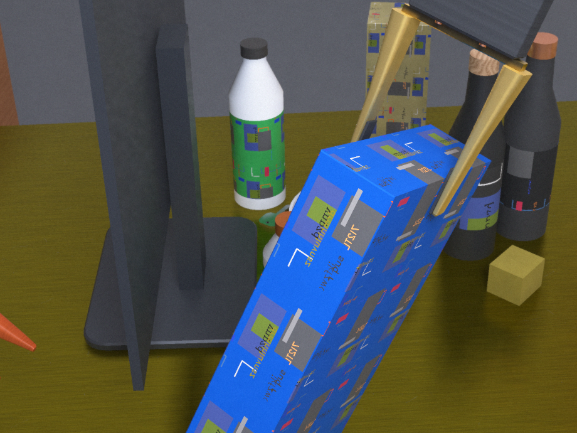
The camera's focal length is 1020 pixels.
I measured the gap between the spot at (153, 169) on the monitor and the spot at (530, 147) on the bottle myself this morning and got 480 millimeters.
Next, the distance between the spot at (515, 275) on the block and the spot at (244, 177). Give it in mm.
389
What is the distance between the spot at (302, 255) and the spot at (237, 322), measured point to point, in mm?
434
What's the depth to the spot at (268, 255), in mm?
1117
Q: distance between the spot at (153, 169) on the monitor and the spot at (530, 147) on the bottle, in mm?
480
